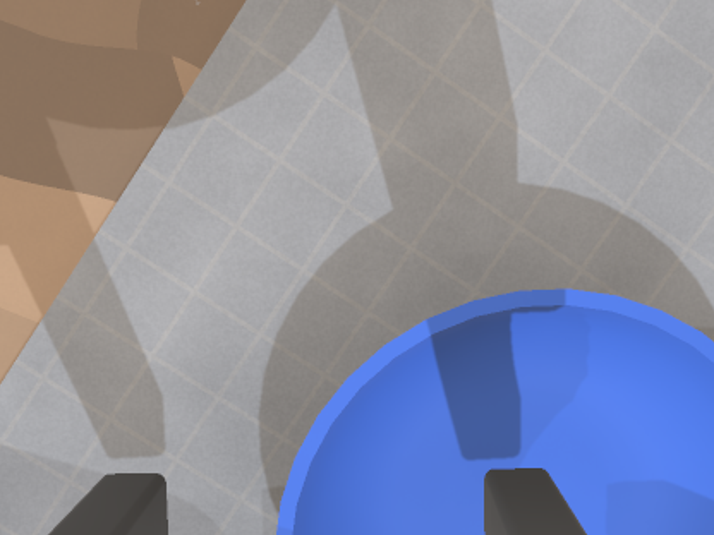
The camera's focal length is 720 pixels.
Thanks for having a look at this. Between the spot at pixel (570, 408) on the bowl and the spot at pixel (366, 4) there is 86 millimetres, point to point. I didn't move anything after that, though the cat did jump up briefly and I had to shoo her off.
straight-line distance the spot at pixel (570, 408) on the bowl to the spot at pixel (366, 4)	86 millimetres
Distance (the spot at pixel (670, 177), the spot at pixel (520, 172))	29 millimetres
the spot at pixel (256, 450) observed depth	142 millimetres
